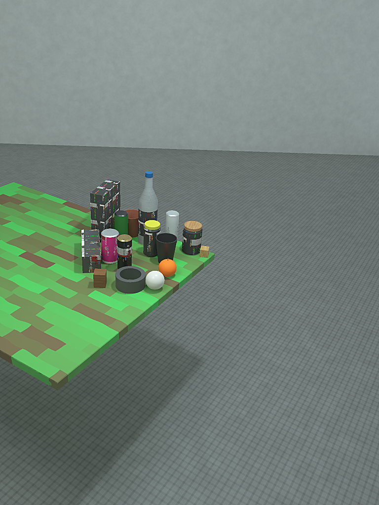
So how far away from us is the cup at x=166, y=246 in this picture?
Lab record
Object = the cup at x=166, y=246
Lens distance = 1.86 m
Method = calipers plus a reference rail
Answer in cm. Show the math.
Distance ~ 186.0 cm (your figure)
So the depth is 186.0 cm.
